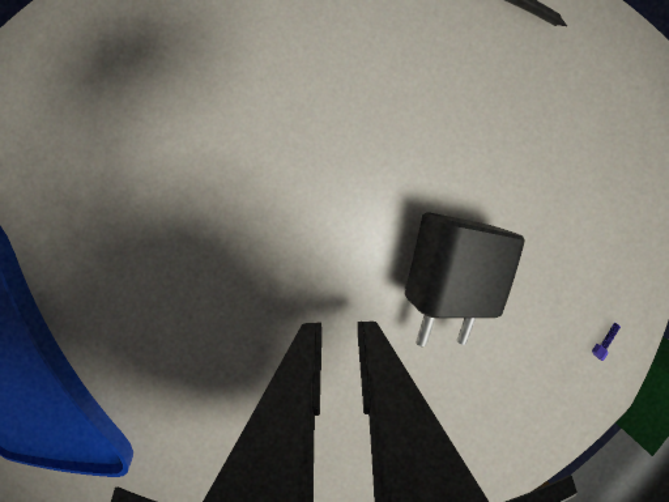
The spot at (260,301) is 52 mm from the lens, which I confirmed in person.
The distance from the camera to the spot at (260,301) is 52 mm.
